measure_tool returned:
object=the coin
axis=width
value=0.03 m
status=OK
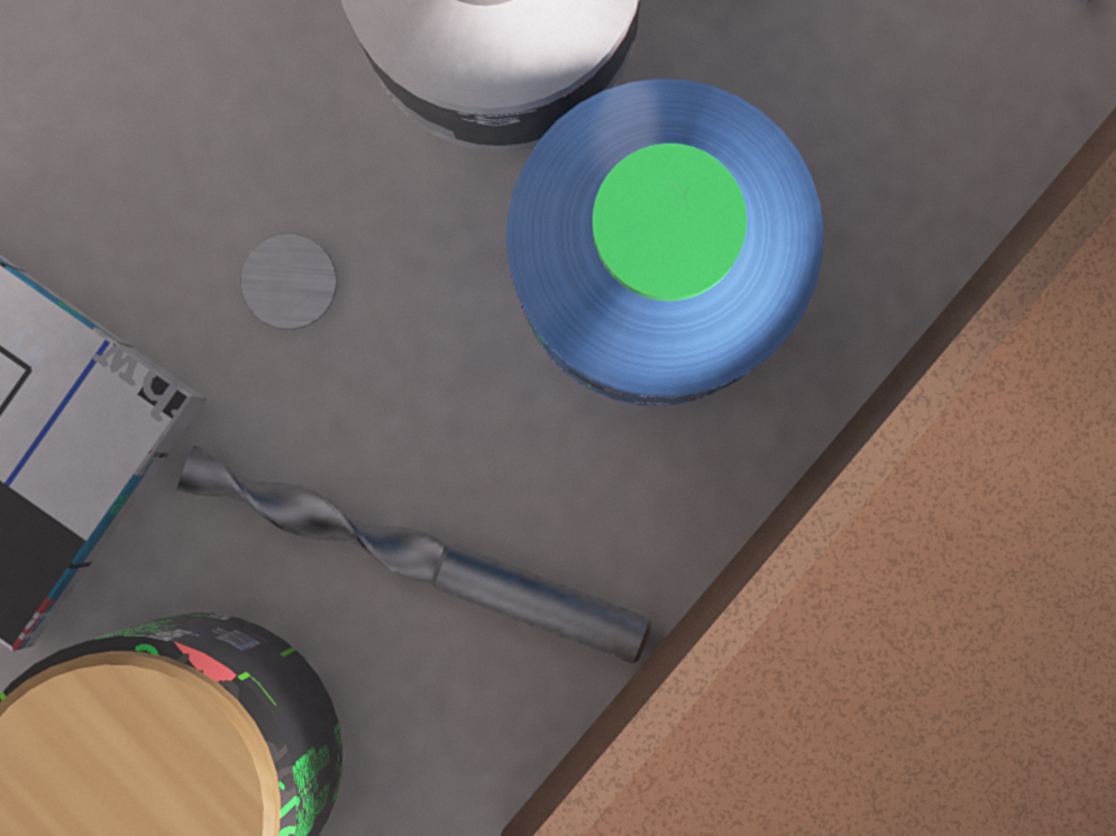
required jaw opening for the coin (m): 0.03
